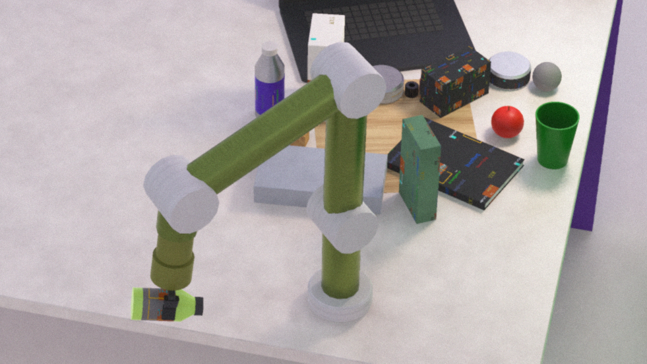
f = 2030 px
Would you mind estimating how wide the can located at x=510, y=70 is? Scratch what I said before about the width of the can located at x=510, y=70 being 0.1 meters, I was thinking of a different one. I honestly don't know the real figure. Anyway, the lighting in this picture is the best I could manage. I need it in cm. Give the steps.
Depth ~ 391.1 cm
Edge pixels: (491, 70), (530, 70)
Apparent size = 530 - 491 = 39 px
True size = depth * apparent size / focal length = 391.1 * 39 / 2030 = 7.5 cm
